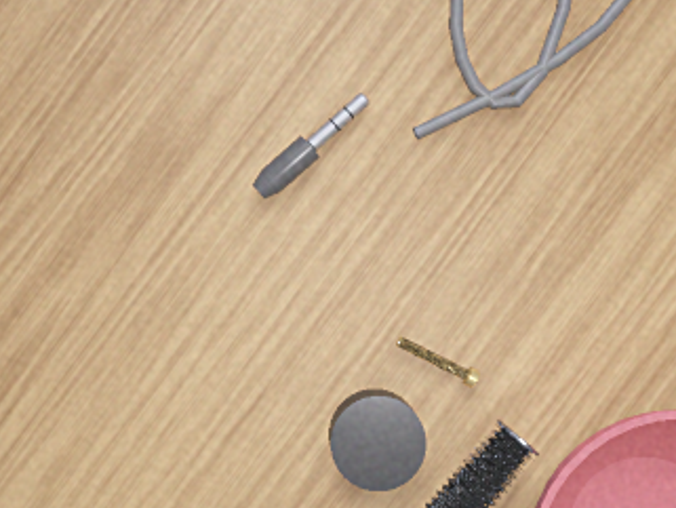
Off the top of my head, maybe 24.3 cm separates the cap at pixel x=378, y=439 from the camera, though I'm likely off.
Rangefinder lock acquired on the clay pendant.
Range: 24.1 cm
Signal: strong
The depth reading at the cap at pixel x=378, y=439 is 29.9 cm.
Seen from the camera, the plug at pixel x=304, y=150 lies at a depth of 29.7 cm.
